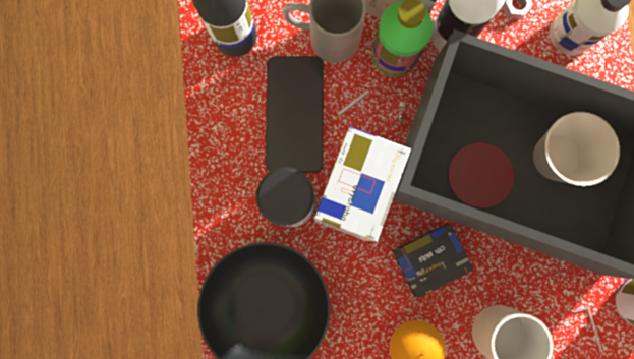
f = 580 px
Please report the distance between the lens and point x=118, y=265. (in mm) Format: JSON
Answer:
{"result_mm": 1659}
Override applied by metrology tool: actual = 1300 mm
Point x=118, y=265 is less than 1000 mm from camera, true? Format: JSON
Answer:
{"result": false}
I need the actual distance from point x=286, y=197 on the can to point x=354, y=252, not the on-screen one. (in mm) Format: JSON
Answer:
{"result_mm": 126}
